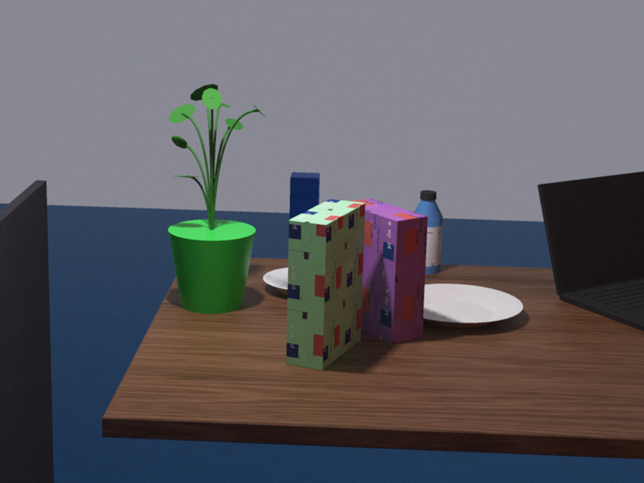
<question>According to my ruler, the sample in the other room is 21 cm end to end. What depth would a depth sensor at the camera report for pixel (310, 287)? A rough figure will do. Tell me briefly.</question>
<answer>I'd say 205 cm.</answer>
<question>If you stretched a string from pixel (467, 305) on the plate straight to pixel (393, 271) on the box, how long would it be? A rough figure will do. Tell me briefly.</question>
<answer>roughly 27 cm</answer>
